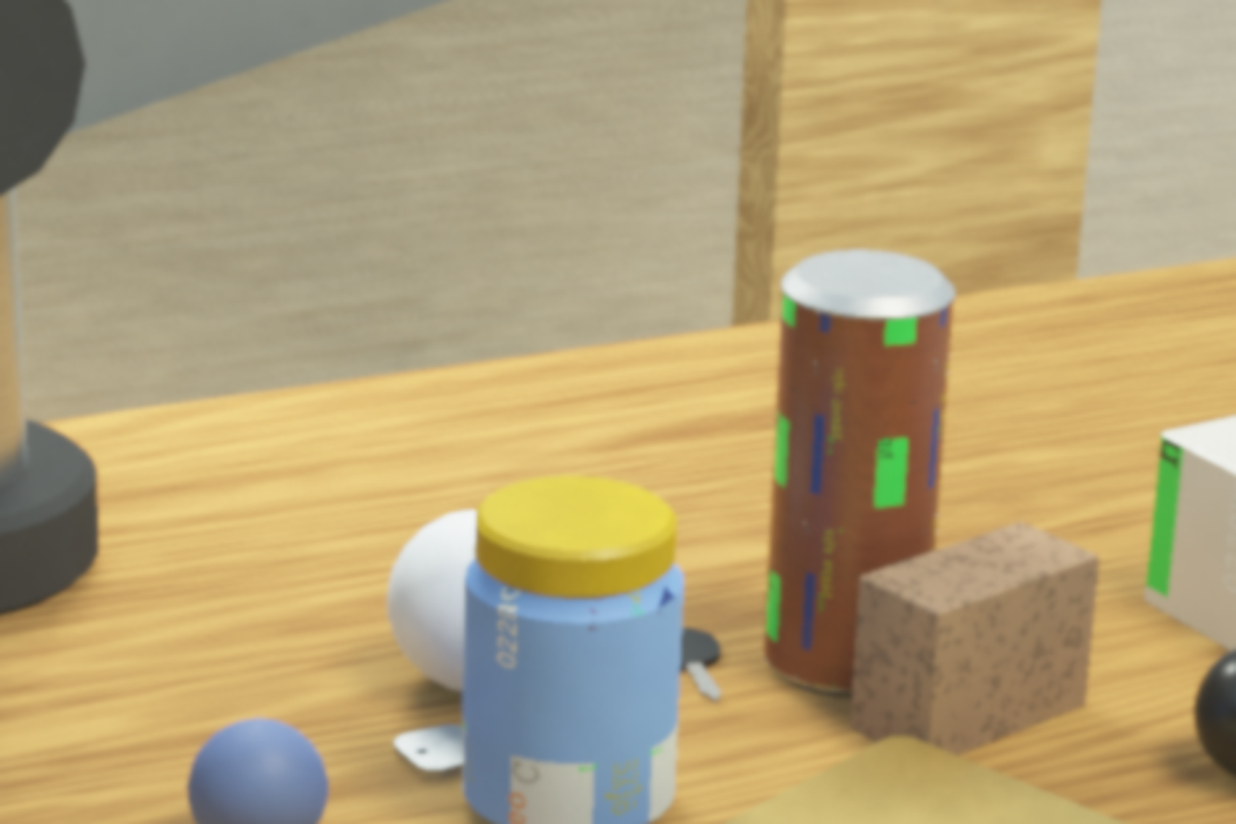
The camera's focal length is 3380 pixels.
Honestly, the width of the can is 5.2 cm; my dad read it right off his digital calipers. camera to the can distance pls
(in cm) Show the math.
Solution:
Actual size = 5.2 cm (given)
Opposite edges: (774, 468), (940, 480)
Size in the image = √((940 - 774)² + (480 - 468)²) = 166 px
Depth = focal length × actual size / size in the image = 3380 × 5.2 / 166 = 105.9 cm
